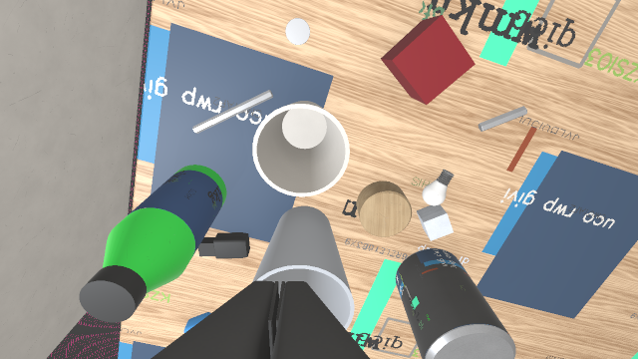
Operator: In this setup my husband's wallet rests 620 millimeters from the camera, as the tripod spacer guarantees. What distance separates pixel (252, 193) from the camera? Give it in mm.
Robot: 316
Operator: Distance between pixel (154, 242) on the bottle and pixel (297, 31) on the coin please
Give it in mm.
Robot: 193
